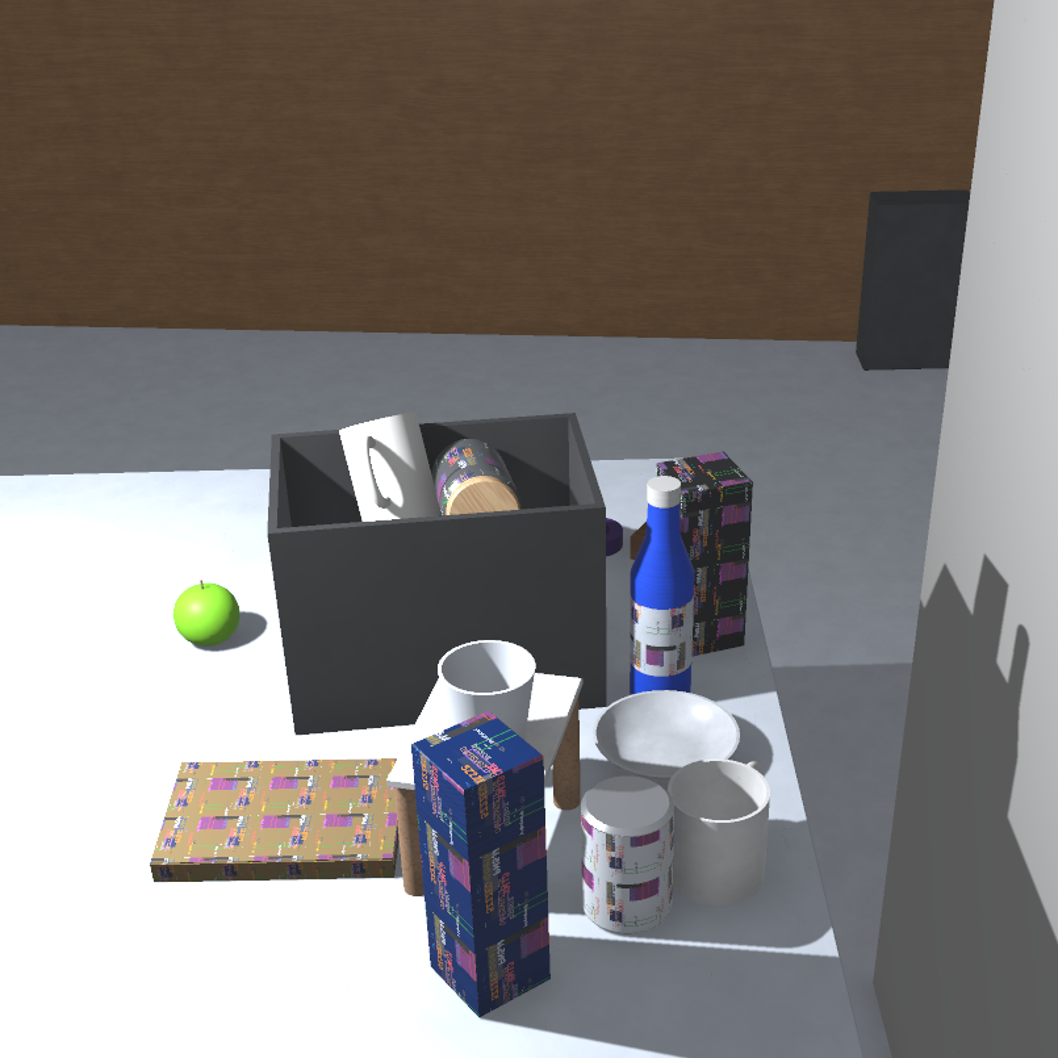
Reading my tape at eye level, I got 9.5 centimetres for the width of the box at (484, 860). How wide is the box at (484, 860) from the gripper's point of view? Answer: According to the information above, 9.5 centimetres.
